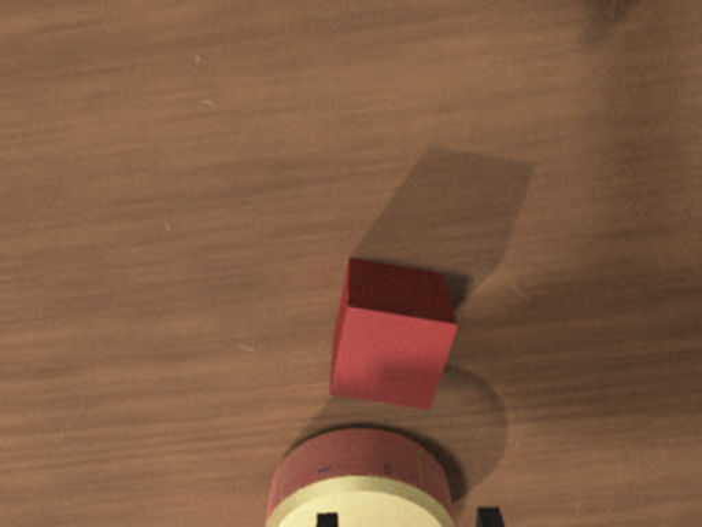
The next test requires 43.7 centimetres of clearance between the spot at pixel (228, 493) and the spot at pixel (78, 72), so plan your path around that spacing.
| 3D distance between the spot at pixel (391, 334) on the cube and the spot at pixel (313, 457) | 8.6 centimetres |
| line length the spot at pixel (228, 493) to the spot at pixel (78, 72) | 20 centimetres |
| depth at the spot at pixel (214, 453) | 25.9 centimetres |
